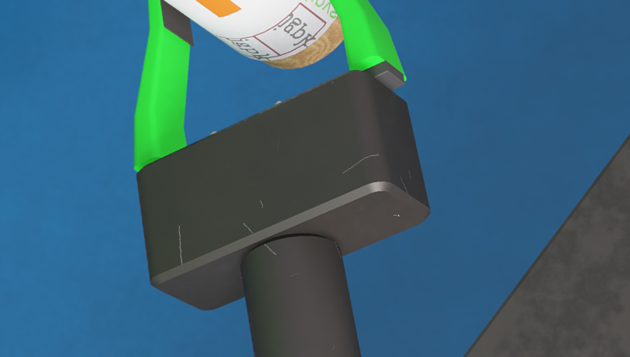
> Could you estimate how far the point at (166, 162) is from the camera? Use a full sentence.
Along the camera's viewing axis, the point at (166, 162) is 0.78 metres out.
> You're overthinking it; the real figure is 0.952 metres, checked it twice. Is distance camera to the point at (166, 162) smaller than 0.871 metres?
no
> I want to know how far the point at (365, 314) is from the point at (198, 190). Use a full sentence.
Measured in 3D, the distance from the point at (365, 314) to the point at (198, 190) is 1.193 metres.
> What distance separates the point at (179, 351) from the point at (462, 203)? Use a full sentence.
The segment joining the point at (179, 351) and the point at (462, 203) has a length of 0.385 metres.
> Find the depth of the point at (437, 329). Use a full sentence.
The distance from the camera to the point at (437, 329) is 2.103 metres.
